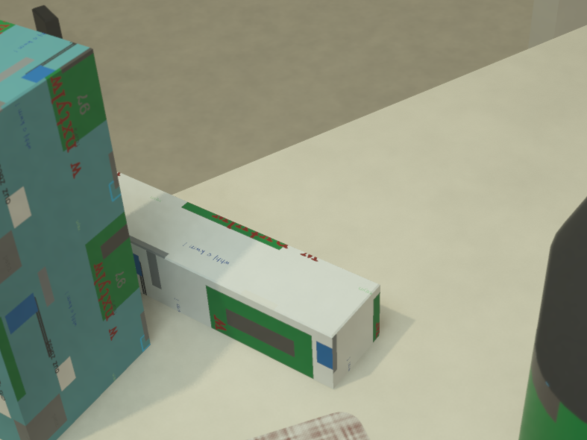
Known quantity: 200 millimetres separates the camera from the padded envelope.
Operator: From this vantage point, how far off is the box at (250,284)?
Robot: The z-distance from the camera to the box at (250,284) is 505 millimetres.
